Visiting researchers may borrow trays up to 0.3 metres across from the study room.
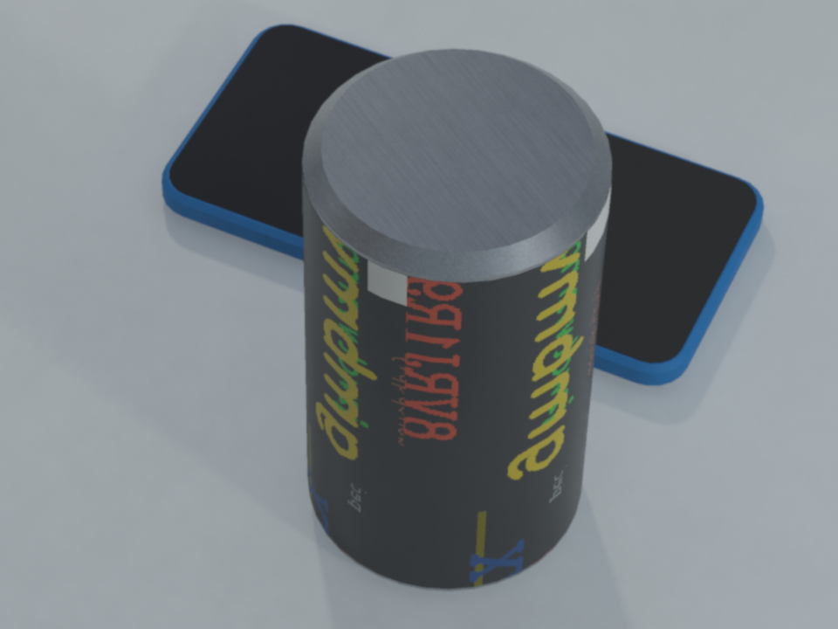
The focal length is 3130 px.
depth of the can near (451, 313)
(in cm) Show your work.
Real size ≈ 6.5 cm
Opposite edges: (305, 319), (597, 319)
Apparent size = 597 - 305 = 292 px
Distance = focal length * real size / apparent size = 3130 * 6.5 / 292 = 69.7 cm
